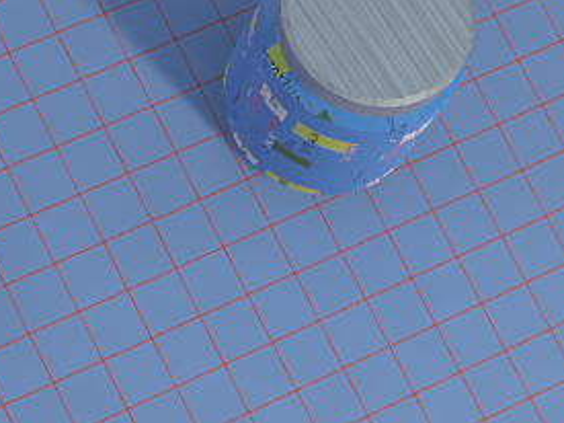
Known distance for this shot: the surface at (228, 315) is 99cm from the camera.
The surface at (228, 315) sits 99cm from the camera.
